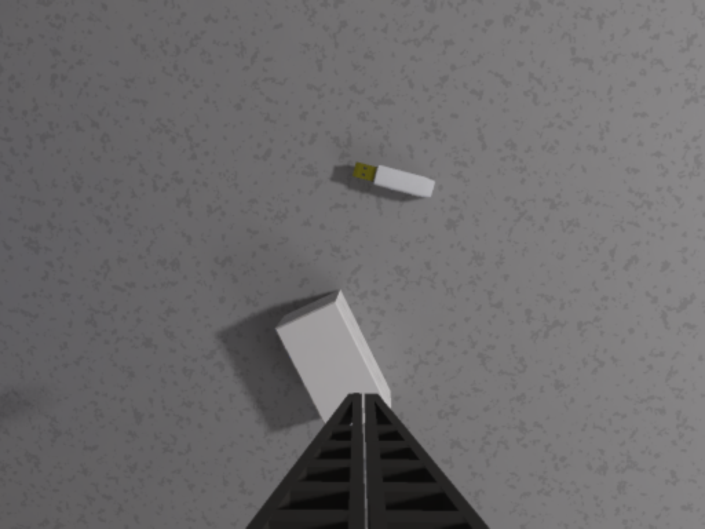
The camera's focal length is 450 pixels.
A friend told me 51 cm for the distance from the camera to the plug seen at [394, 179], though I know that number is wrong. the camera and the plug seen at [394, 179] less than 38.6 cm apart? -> Yes.
